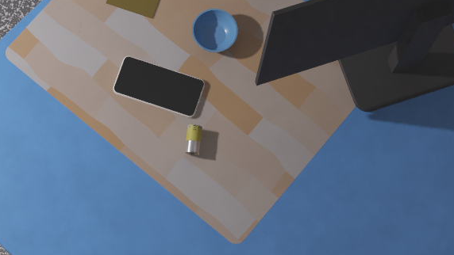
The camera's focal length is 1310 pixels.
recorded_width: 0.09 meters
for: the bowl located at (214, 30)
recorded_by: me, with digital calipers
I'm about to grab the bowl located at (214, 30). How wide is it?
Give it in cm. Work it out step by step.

Actual span: about 9.0 cm, as given
There's nothing to calculate: the width is 9.0 cm.
